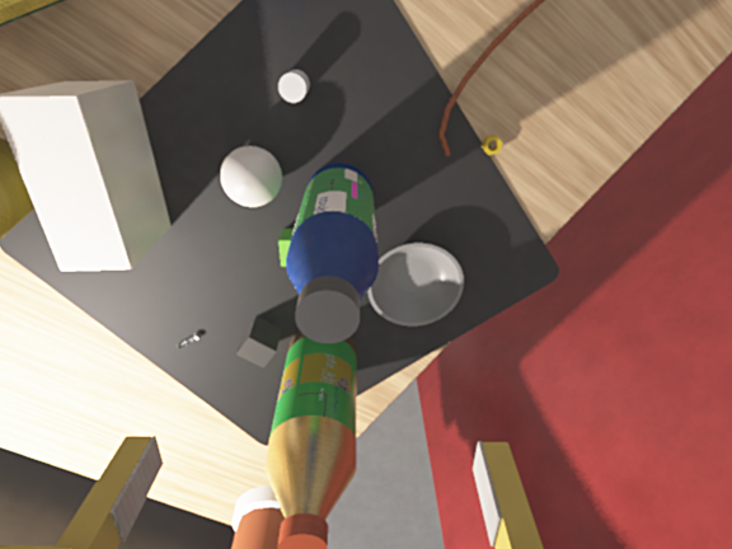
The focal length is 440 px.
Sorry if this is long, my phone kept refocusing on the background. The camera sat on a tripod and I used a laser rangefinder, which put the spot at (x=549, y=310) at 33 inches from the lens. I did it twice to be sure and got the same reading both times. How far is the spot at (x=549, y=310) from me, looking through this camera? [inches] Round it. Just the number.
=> 33
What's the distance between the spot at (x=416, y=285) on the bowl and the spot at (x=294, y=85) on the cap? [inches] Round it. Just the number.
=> 8
